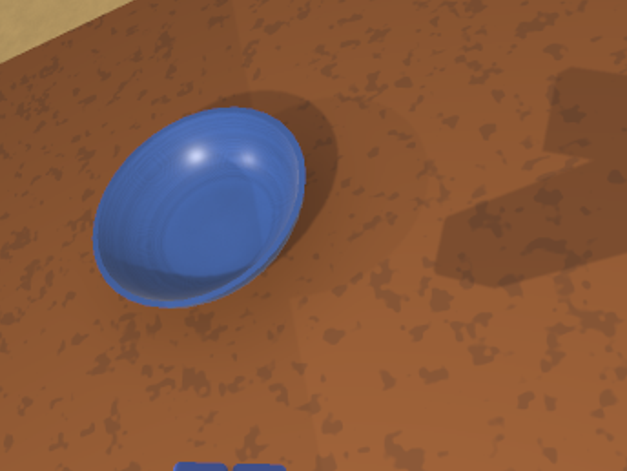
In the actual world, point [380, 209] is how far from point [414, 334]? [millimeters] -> 64 millimeters
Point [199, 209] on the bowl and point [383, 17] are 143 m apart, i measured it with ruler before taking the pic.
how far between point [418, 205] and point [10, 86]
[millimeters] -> 311 millimeters
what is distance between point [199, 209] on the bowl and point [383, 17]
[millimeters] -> I think there's been a mix-up: it looks like 143 millimeters, not 143 m.
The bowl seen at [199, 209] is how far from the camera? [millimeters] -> 379 millimeters
